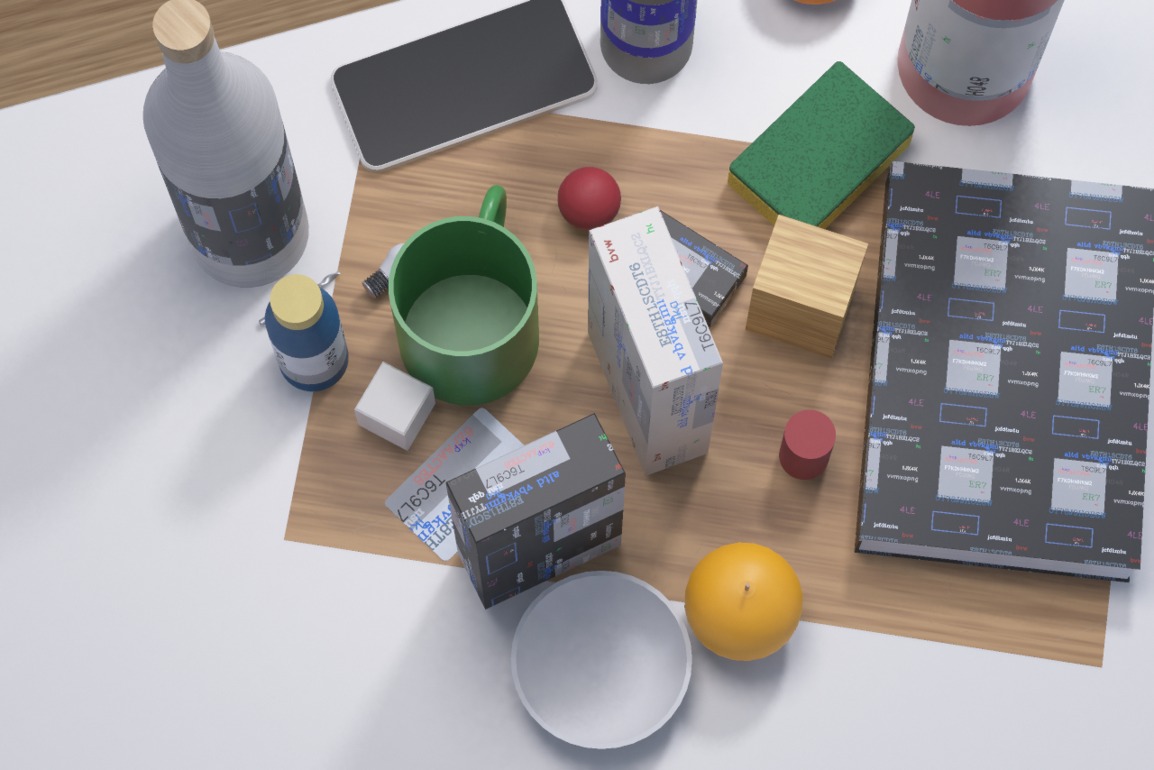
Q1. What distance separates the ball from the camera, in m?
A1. 1.65 metres

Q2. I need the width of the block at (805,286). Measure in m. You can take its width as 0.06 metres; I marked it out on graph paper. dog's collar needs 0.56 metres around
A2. 0.06 metres

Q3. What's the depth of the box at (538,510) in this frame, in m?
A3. 1.55 metres

